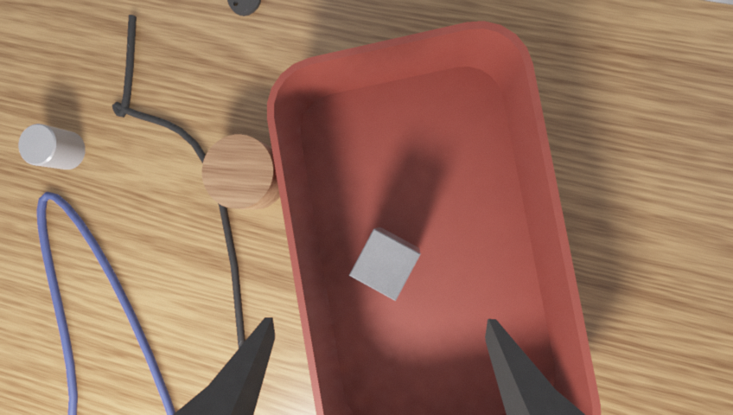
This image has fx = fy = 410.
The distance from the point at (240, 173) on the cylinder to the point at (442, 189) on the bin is 14.5 centimeters.
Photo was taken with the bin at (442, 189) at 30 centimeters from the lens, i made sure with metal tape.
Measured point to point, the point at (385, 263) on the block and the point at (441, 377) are 10.9 centimeters apart.
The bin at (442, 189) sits 30 centimeters from the camera.
